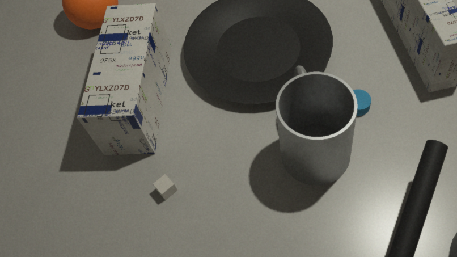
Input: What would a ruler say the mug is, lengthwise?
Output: 0.13 m
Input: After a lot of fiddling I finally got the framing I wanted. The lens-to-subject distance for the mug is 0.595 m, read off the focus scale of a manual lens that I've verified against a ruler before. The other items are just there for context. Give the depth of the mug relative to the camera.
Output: 0.595 m
